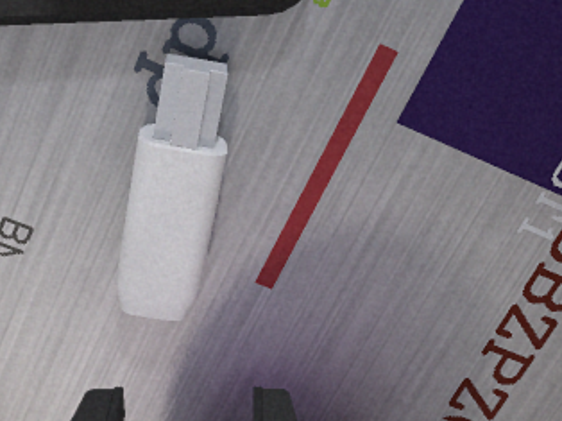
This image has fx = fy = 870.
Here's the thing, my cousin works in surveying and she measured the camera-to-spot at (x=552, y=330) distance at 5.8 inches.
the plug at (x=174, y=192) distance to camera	4.8 inches
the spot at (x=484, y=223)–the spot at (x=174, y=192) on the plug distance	1.9 inches
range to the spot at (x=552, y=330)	5.8 inches
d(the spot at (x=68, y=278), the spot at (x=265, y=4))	2.1 inches
